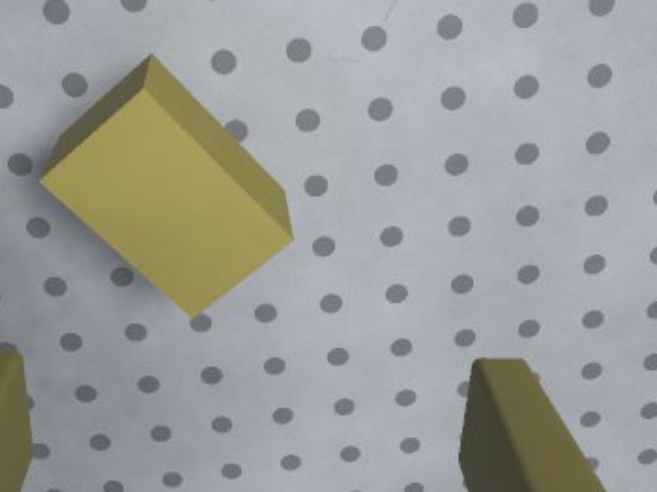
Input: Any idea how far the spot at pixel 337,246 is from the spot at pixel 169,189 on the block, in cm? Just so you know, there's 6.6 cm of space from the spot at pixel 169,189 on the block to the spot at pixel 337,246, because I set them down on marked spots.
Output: 6.6 cm.
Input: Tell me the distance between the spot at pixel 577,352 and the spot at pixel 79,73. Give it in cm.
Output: 18.1 cm.
